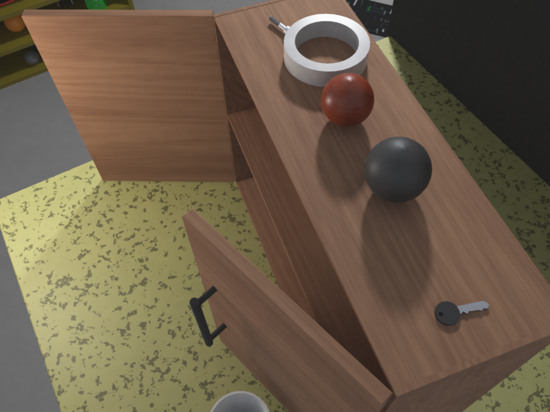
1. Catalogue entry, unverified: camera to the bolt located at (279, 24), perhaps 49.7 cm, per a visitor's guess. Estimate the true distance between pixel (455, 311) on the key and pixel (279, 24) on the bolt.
41.2 cm
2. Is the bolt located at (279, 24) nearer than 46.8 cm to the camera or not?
No
